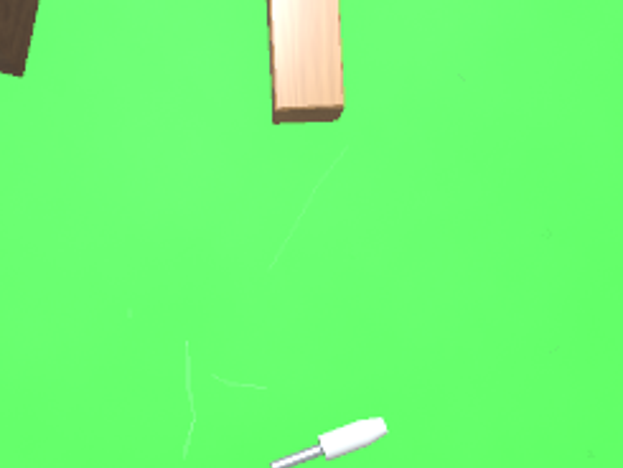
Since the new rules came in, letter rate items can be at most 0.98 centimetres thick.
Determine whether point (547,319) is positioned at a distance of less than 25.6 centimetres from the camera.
yes

